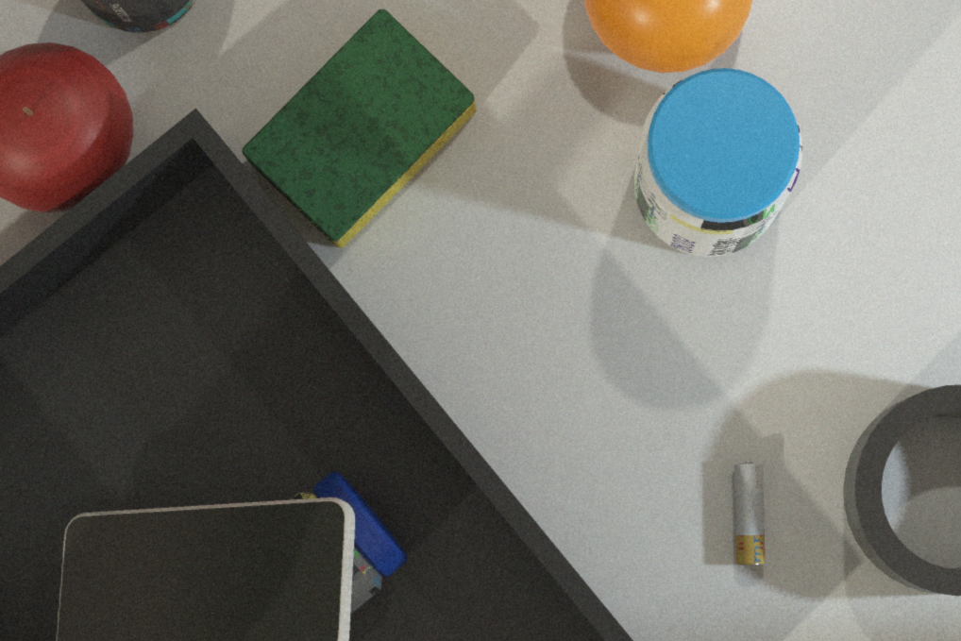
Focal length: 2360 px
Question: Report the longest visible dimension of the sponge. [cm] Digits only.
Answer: 10

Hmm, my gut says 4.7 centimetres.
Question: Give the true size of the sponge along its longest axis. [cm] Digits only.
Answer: 10

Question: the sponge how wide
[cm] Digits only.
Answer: 6.9

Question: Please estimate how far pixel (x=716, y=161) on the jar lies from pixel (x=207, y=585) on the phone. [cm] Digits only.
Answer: 30.7

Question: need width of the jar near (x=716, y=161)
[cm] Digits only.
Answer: 7.2

